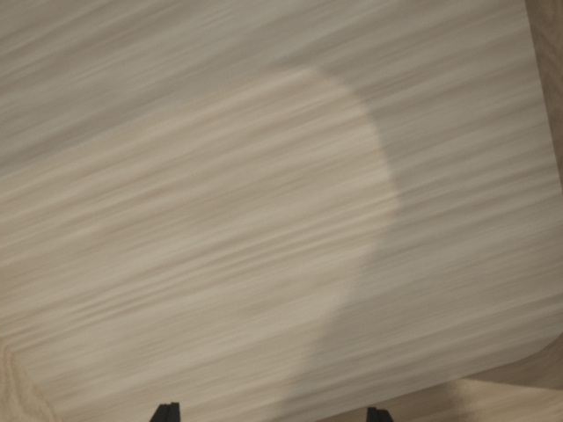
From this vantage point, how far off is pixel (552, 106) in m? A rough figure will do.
0.14
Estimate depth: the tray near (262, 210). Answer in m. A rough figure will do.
0.15
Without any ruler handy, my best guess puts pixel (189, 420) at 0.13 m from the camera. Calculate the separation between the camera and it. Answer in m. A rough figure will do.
0.18
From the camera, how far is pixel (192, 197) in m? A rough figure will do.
0.15
